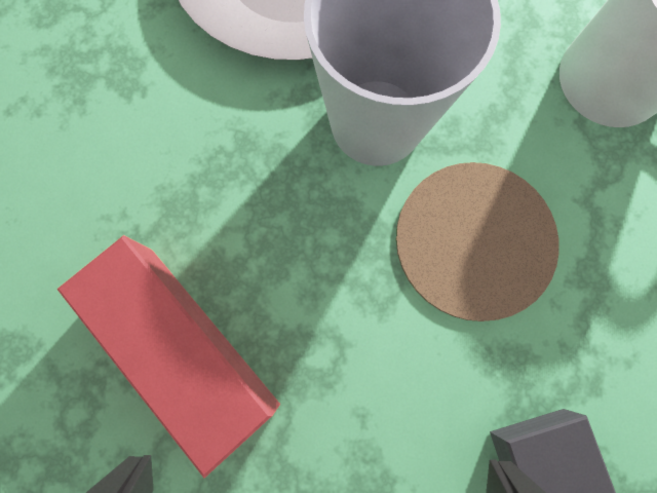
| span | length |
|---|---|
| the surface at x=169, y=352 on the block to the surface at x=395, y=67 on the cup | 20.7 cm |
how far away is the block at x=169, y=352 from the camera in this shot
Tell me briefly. The depth is 22.4 cm.
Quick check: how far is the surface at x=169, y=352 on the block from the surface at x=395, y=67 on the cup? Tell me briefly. That's given as 20.7 cm.
